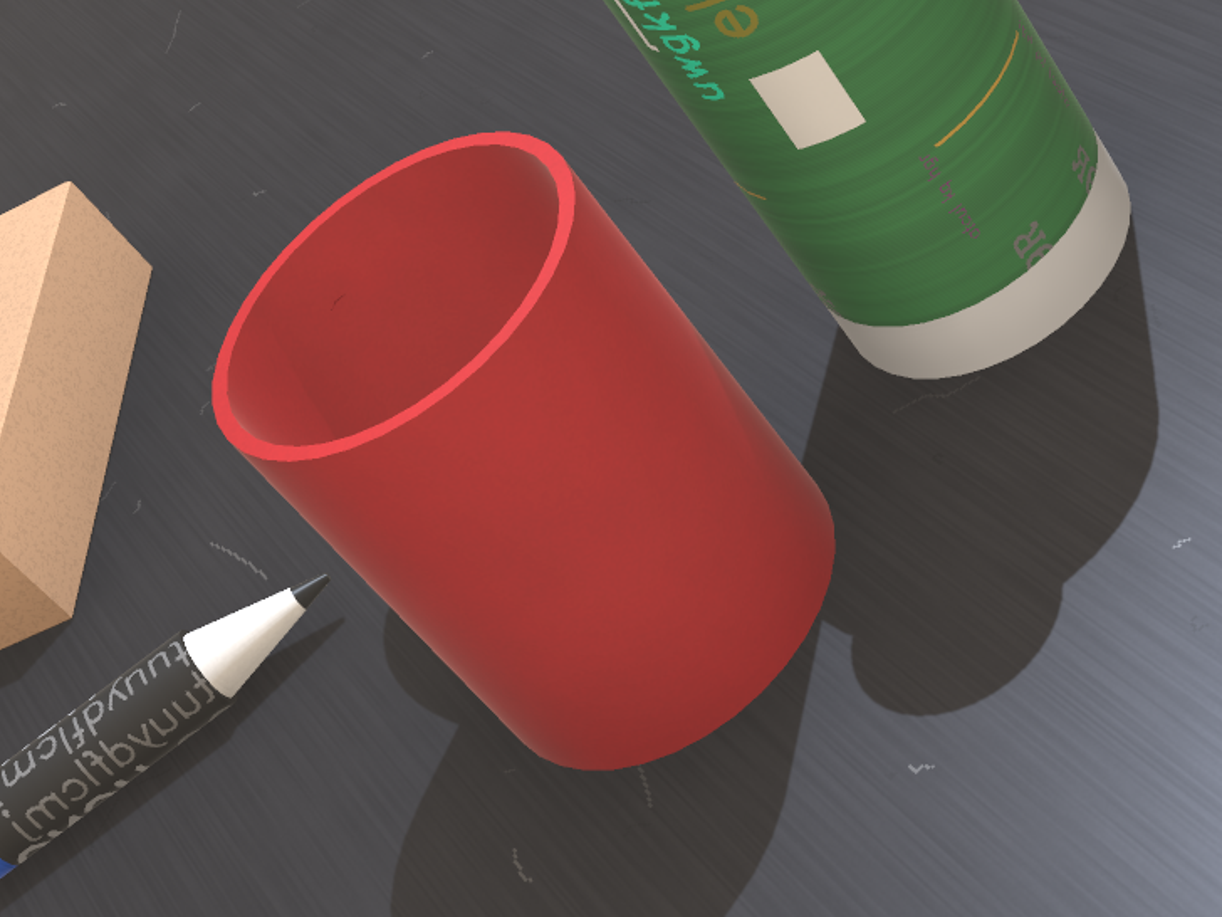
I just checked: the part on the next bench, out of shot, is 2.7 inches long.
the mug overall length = 4.5 inches
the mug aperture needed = 2.7 inches
